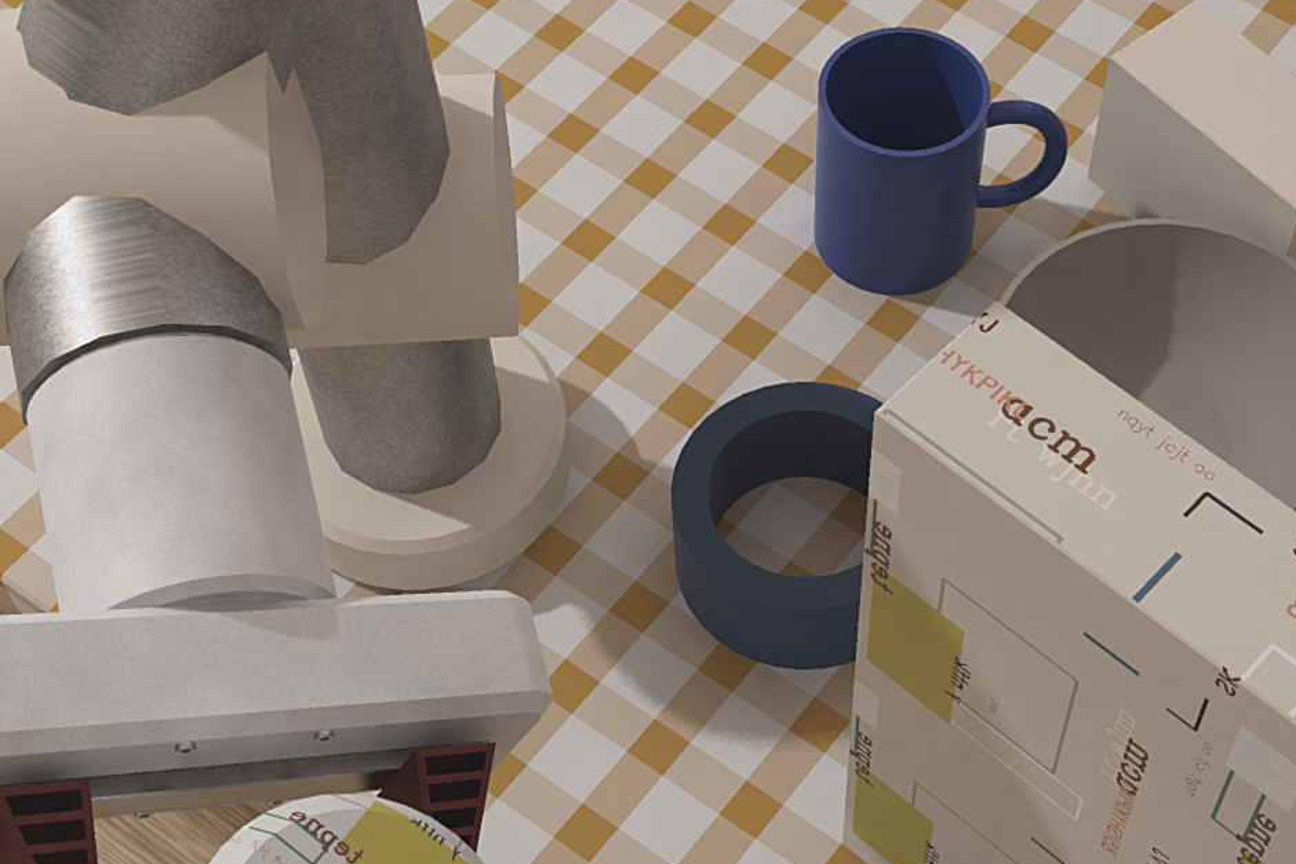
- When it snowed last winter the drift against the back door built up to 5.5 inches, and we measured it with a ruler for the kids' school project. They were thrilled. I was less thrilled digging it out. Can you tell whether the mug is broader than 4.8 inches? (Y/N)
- N.
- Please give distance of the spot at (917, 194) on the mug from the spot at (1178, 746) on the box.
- 14.8 inches.
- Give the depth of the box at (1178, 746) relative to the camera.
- 23.1 inches.
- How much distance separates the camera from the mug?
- 35.5 inches.
